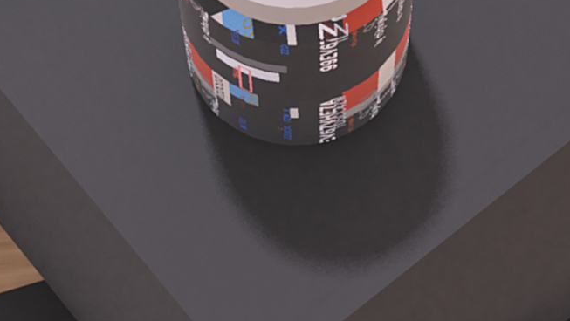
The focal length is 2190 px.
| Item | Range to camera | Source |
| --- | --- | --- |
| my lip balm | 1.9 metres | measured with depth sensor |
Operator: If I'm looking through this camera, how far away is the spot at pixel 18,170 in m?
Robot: 0.756
